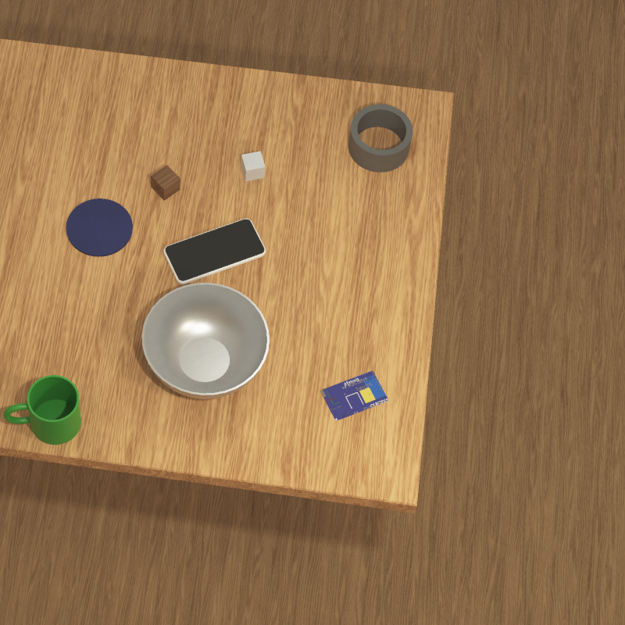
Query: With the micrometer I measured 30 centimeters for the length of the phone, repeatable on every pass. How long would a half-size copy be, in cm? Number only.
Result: 15
